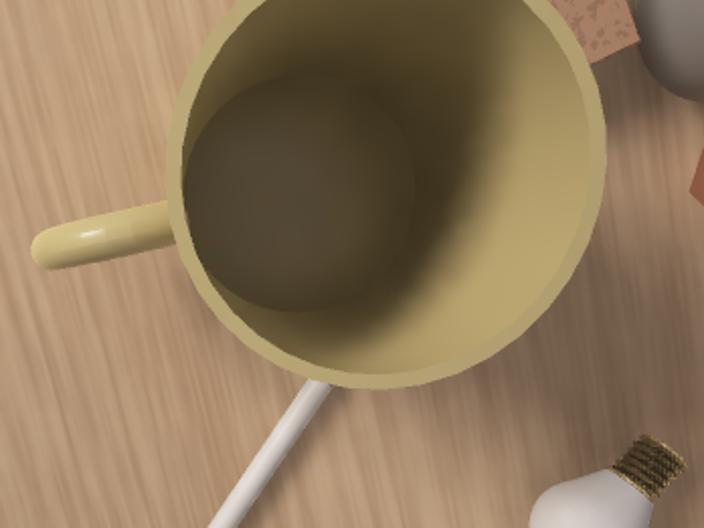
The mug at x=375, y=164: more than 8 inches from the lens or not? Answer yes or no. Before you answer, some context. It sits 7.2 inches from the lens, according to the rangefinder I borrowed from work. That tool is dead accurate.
no
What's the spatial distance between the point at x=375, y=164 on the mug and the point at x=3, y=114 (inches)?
3.7
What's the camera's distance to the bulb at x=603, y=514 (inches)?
7.1
